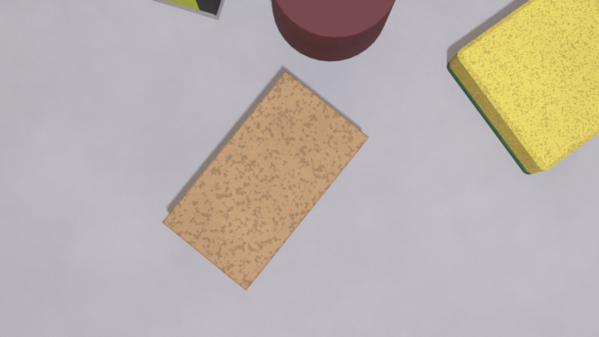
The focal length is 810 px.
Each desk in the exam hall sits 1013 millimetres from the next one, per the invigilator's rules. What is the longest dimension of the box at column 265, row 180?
Approximately 92 millimetres
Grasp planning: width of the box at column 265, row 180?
Approximately 51 millimetres
